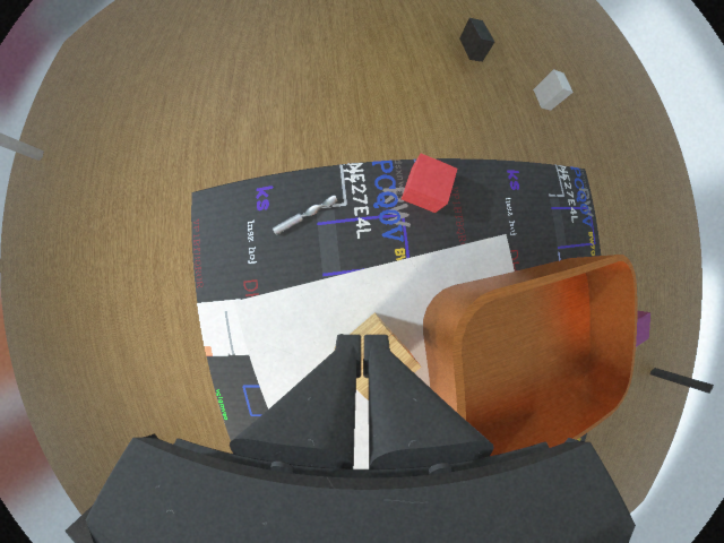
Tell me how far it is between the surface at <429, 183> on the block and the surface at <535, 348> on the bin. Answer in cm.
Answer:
24.9 centimetres
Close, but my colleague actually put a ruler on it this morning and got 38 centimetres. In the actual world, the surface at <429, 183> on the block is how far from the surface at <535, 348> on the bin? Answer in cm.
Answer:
38 centimetres
